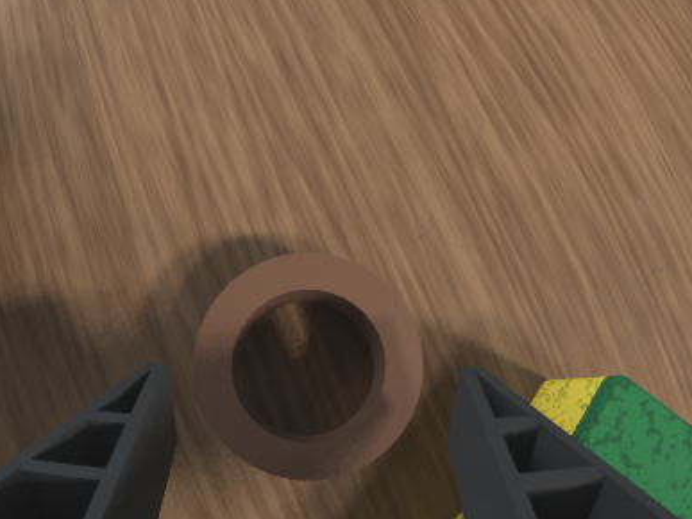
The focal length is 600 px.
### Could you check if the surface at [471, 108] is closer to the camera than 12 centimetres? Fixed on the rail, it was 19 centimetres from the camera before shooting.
No

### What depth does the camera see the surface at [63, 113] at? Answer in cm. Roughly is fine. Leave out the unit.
18

